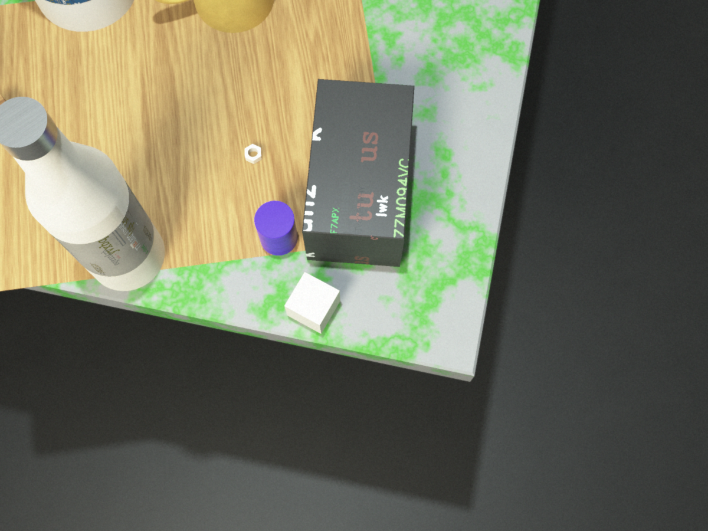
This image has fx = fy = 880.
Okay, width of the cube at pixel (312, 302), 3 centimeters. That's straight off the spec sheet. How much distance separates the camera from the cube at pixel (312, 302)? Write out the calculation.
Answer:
Real size = 3.0 cm (from the question)
Edges: (293, 292), (332, 313)
Apparent size = √((332 − 293)² + (313 − 292)²) = 44 px
Distance = focal length × real size / apparent size = 880 × 3.0 / 44 = 60.0 cm
